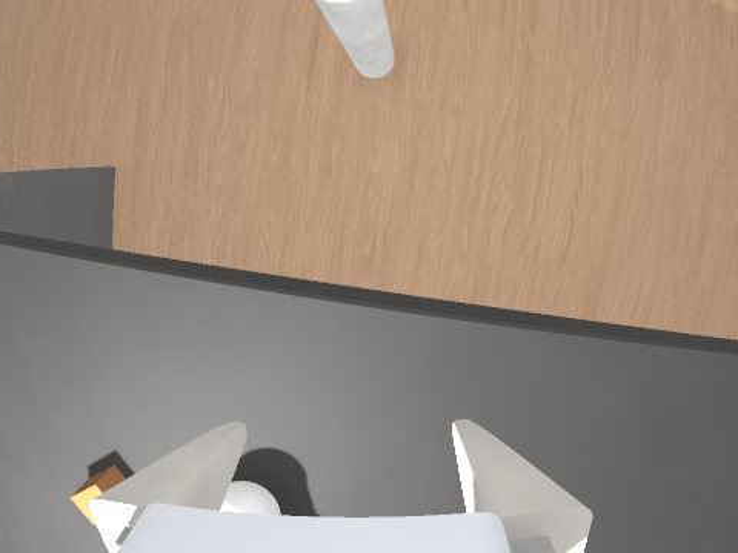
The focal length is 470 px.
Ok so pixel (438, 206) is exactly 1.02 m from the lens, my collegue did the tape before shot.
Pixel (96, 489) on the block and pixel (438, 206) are 0.89 m apart.
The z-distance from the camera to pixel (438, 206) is 1.02 m.
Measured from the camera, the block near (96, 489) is 0.26 m away.
